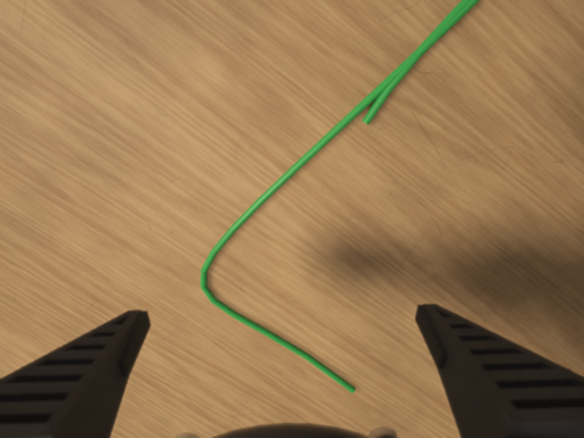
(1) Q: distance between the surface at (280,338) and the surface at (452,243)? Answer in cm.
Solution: Roughly 10.8 cm
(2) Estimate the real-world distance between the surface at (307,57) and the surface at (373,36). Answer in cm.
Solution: Roughly 2.9 cm
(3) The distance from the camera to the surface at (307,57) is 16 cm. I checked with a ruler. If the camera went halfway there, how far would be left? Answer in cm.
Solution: 8 cm
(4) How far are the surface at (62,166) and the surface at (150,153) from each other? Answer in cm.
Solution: Roughly 4.8 cm
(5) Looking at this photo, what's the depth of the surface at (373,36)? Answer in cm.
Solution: Roughly 15.5 cm
